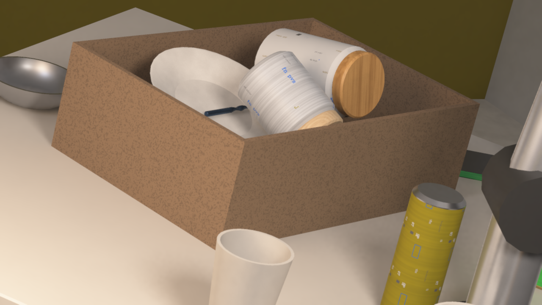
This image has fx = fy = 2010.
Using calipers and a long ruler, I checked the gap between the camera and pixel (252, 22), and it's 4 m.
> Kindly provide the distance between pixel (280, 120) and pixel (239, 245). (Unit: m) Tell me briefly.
In the real scene, pixel (280, 120) and pixel (239, 245) are separated by 0.21 m, point to point.
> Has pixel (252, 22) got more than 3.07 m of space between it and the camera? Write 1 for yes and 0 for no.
1
